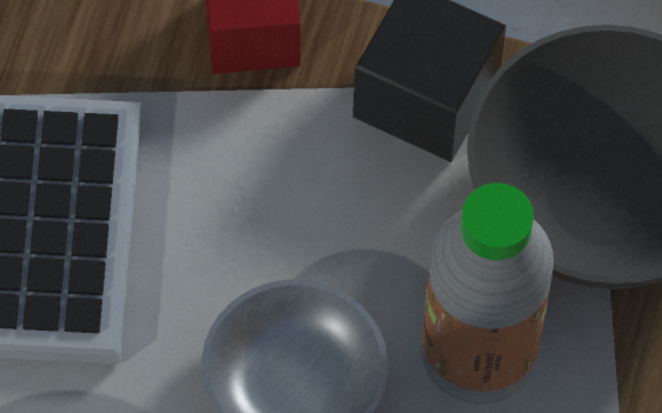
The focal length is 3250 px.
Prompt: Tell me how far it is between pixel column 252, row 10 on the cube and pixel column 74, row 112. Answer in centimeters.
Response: 10

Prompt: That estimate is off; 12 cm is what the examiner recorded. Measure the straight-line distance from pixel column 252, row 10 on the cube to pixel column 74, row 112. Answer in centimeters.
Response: 12

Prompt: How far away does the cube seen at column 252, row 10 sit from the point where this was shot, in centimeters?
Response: 190

